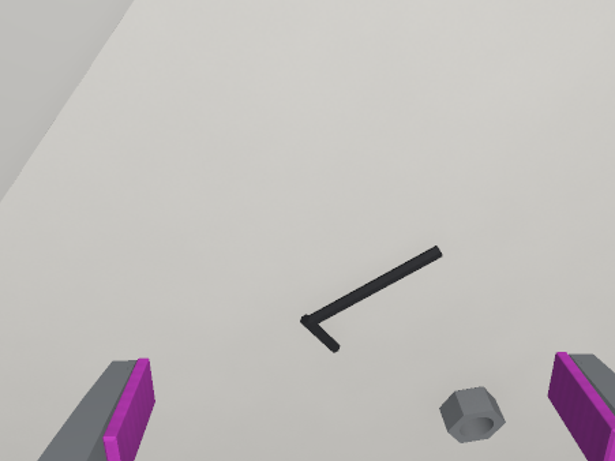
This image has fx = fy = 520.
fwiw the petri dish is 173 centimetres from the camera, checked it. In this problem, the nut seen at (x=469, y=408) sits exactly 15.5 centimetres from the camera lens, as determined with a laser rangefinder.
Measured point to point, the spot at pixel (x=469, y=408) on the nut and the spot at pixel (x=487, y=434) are 1.4 centimetres apart.
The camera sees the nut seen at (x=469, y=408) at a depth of 15.5 centimetres.
